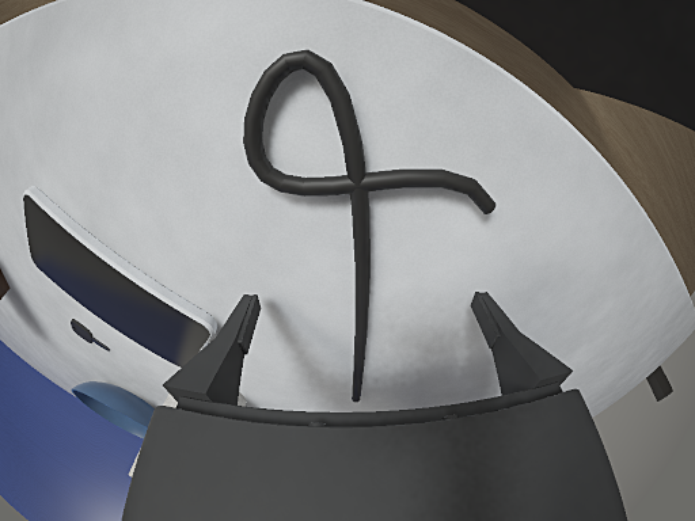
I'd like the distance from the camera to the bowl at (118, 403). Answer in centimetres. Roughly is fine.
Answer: Relative to the camera, the bowl at (118, 403) sits at a depth of 19 cm.
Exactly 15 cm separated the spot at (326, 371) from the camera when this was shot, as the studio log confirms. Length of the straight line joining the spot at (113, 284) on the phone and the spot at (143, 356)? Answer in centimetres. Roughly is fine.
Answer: The segment joining the spot at (113, 284) on the phone and the spot at (143, 356) has a length of 9 cm.
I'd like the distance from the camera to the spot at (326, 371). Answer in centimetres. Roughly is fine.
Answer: Relative to the camera, the spot at (326, 371) sits at a depth of 15 cm.
